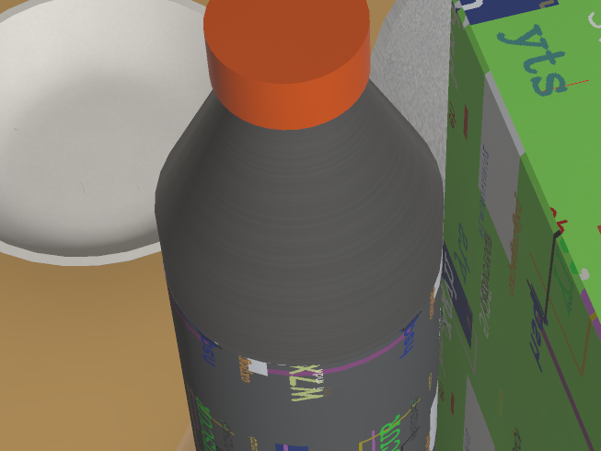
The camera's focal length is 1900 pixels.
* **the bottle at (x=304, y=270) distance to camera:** 36.2cm
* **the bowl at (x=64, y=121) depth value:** 55.5cm
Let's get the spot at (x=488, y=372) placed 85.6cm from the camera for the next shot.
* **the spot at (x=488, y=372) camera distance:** 33.5cm
